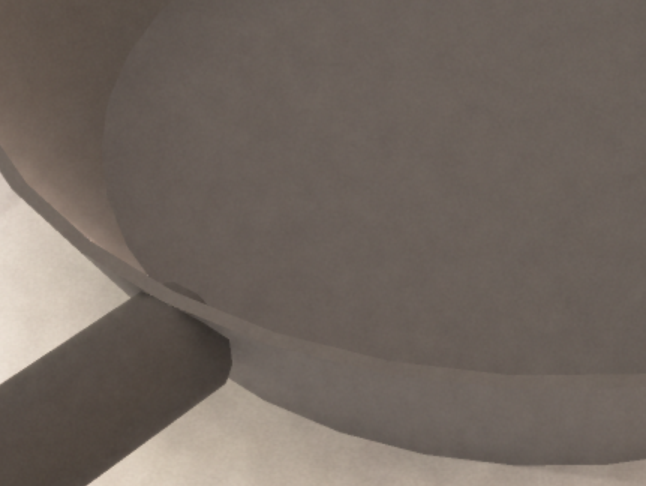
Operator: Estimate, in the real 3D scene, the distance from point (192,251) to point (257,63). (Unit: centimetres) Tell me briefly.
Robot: Taking depth into account, point (192,251) and point (257,63) are 6.2 centimetres apart.
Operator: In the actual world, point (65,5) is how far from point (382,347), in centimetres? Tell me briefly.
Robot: The straight-line distance between point (65,5) and point (382,347) is 11.3 centimetres.
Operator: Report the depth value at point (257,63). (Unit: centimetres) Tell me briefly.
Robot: The distance between the lens and point (257,63) is 49.3 centimetres.
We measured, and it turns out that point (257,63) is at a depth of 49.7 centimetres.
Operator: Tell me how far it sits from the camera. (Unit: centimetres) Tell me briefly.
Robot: Measured from the camera, point (257,63) is 49.7 centimetres away.
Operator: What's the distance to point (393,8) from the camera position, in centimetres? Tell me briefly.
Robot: The depth of point (393,8) is 51 centimetres.
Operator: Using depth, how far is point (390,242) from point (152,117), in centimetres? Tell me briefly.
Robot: Straight-line distance, point (390,242) to point (152,117): 6.6 centimetres.
